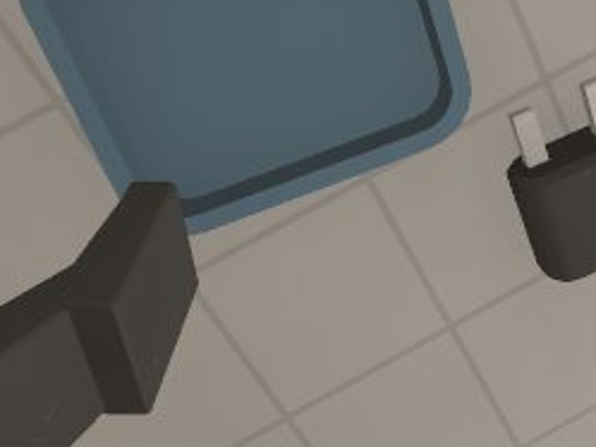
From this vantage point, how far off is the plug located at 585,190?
180 millimetres
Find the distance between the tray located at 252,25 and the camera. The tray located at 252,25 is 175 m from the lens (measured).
Roughly 175 millimetres. The 175 m figure must have the wrong number or unit.
